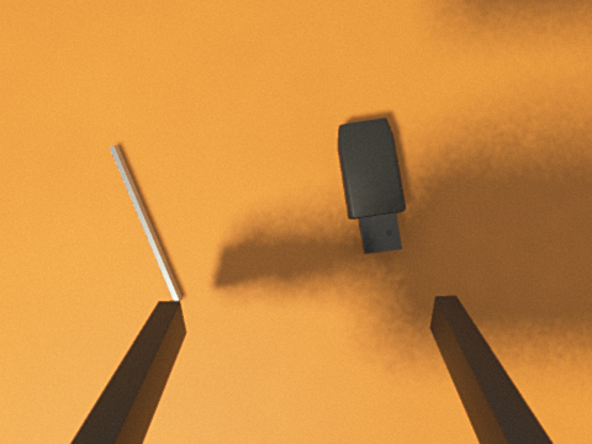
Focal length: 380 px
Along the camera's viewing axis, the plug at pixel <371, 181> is 11.8 cm out.
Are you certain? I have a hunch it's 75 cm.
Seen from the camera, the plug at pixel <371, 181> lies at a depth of 11.8 cm.
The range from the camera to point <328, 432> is 12 cm.
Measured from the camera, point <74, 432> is 12.6 cm away.
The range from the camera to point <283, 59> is 13.2 cm.
